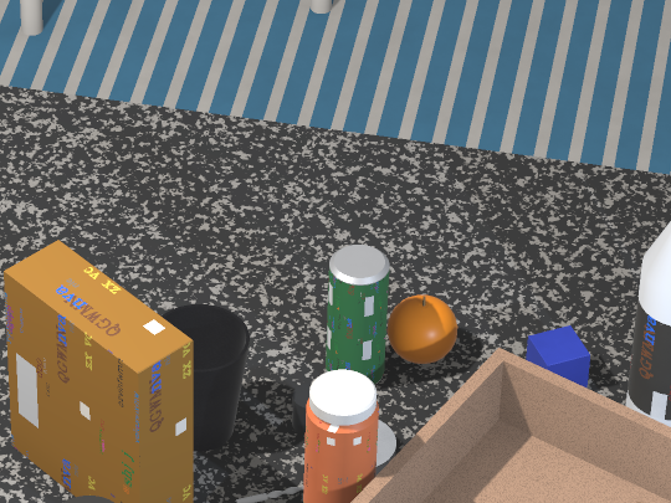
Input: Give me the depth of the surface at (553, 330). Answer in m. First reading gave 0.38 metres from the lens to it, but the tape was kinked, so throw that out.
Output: 3.07
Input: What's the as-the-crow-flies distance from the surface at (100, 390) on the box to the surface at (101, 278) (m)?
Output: 0.1
